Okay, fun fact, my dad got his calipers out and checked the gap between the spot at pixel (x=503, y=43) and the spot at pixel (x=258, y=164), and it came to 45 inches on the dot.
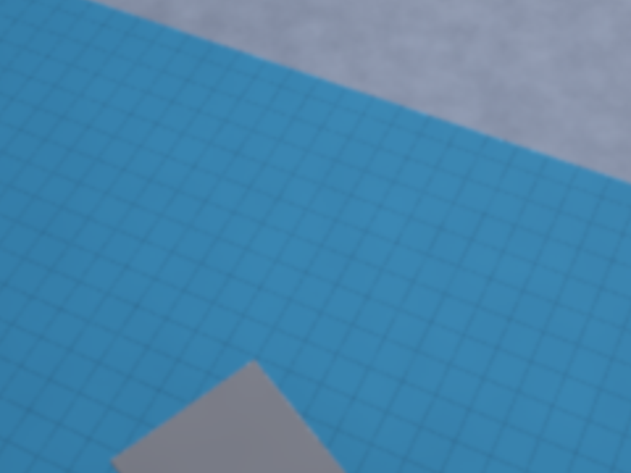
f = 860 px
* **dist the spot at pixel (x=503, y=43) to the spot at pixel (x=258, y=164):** 45 inches.
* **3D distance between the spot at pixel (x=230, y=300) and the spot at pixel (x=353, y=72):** 44.1 inches.
